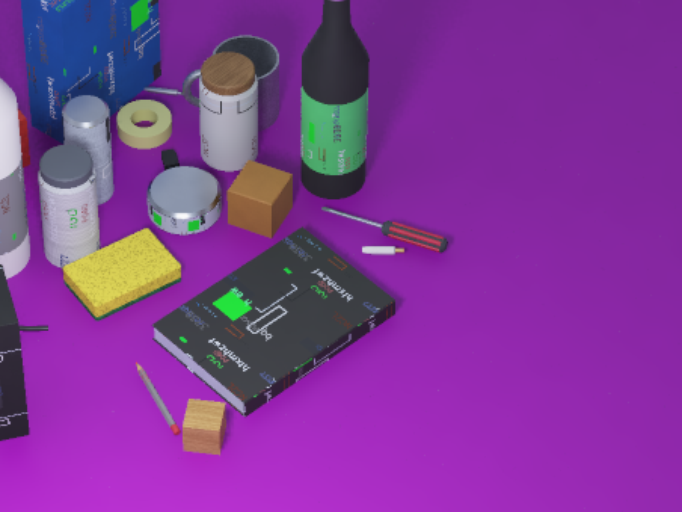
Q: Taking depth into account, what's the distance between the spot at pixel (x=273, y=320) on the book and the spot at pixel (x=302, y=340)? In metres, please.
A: 0.04
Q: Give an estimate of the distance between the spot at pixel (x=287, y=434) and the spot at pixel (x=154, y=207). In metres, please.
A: 0.35
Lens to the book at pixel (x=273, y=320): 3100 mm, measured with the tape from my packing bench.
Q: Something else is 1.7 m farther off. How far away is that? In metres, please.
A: 4.8
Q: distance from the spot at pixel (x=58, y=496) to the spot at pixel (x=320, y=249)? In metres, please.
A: 0.44
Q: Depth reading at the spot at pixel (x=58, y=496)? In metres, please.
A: 2.95
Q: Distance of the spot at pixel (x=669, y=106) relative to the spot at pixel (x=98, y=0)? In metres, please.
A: 0.7
